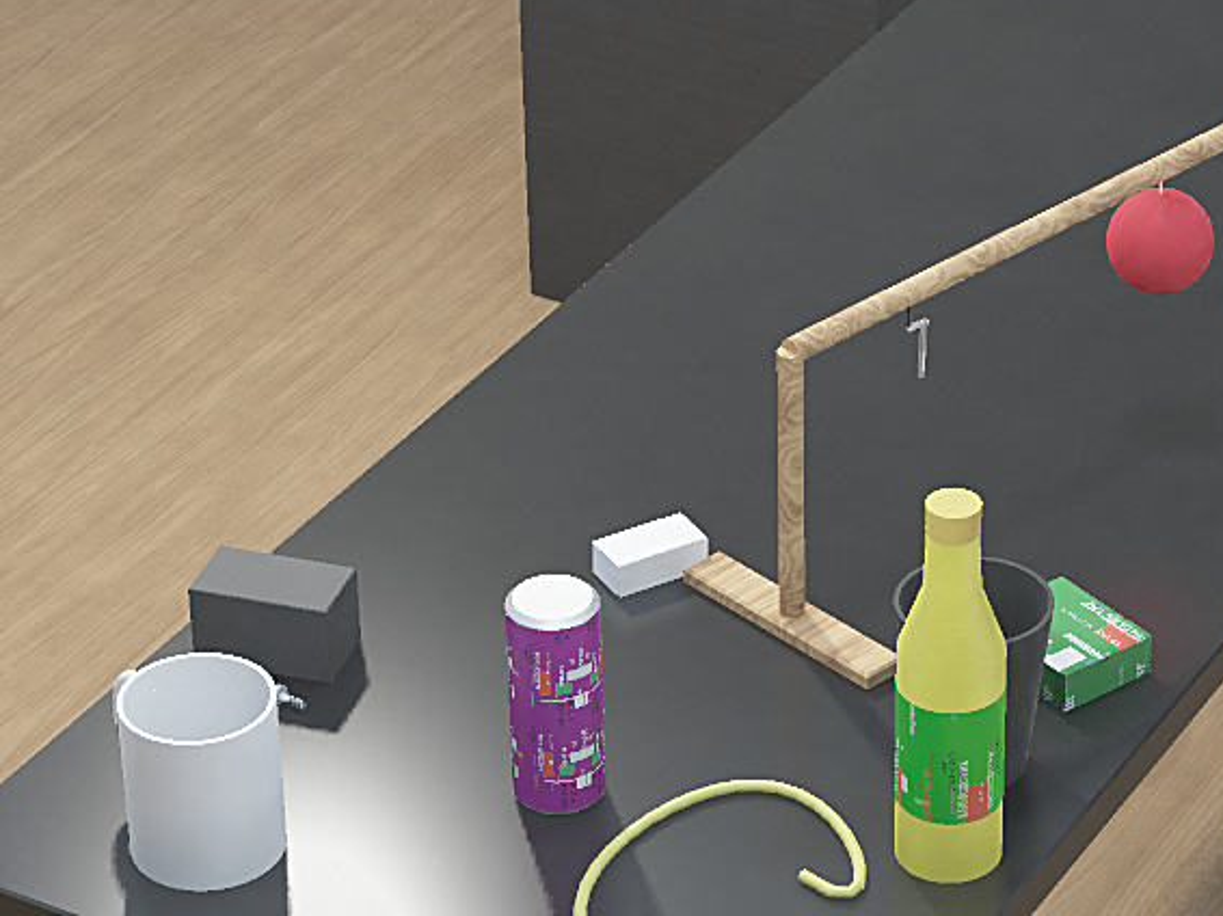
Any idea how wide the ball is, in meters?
The width of the ball is 0.07 m.
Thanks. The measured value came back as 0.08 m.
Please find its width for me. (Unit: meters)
The width of the ball is 0.08 m.
